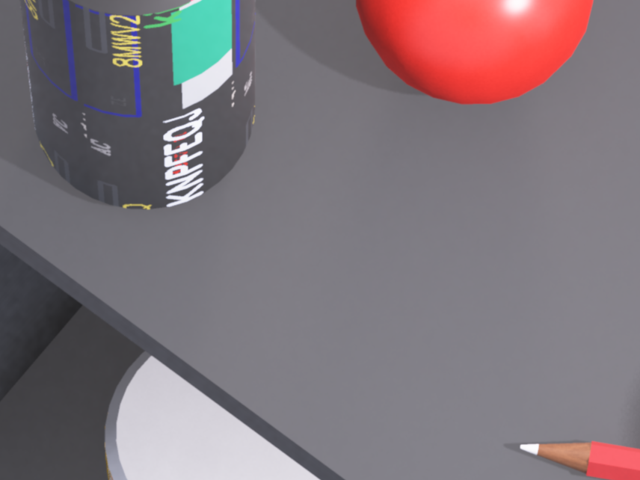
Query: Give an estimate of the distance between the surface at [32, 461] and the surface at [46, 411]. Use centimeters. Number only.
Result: 1.9
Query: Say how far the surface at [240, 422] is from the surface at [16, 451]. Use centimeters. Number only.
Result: 8.6
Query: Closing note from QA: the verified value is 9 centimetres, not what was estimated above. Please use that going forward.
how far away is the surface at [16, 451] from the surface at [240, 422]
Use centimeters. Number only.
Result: 9
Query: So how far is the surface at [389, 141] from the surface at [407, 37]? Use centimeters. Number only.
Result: 4.9
